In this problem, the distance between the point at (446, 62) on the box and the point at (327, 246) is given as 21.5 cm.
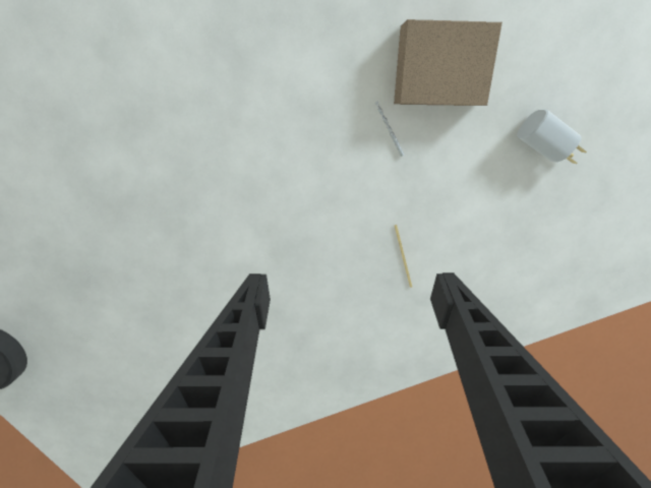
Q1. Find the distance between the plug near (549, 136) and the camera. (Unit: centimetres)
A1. 32.6 centimetres.

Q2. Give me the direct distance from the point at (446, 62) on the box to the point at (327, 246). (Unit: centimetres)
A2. 21.5 centimetres.

